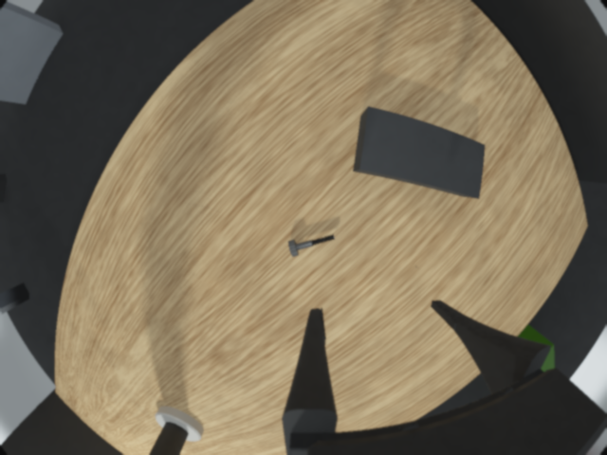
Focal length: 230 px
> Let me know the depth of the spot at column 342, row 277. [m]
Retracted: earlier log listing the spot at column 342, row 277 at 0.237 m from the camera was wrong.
About 0.207 m
